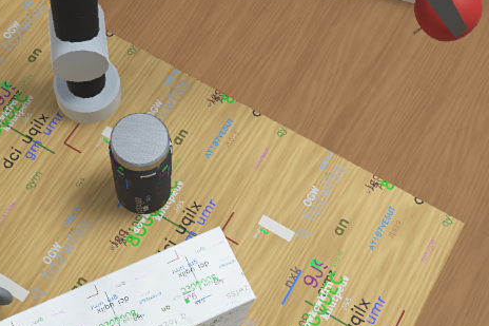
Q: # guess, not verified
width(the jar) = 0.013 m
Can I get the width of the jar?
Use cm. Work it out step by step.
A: Depth: about 68.3 cm
Edges: (111, 163), (171, 163)
Span in the image = 171 - 111 = 60 px
Focal length: about 680 px
Real span = depth * span in the image / focal length = 68.3 * 60 / 680 = 6.0 cm
